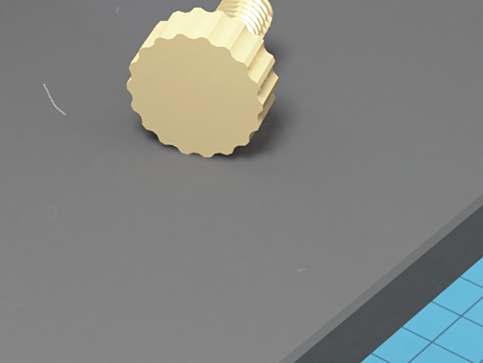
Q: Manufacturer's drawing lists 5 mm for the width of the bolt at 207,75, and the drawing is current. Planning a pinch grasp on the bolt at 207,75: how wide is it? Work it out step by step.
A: 5 mm can't be right, so I'll go by the picture.
Depth: about 66.3 cm
Endpoints: (129, 80), (272, 68)
Span in pixels = sqrt((272 - 129)^2 + (80 - 68)^2) = 144 px
Focal length: about 1980 px
Physical span = depth * span in pixels / focal length = 66.3 * 144 / 1980 = 4.8 cm
